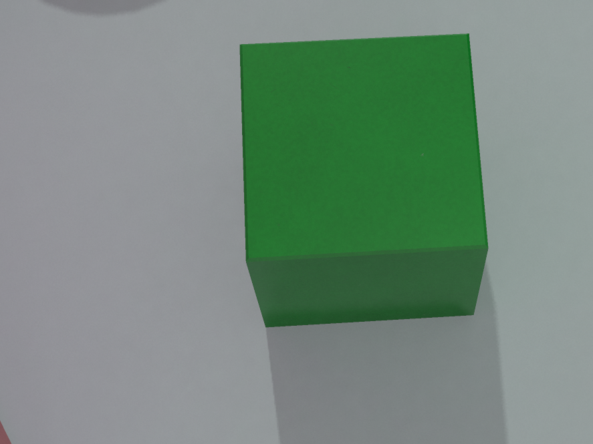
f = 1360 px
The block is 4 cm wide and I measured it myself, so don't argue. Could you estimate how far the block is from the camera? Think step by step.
True size = 4.0 cm (as stated)
Endpoints: (243, 186), (480, 173)
Apparent size = sqrt((480 - 243)^2 + (186 - 173)^2) = 237 px
Distance from the camera = focal length * true size / apparent size = 1360 * 4.0 / 237 = 23.0 cm
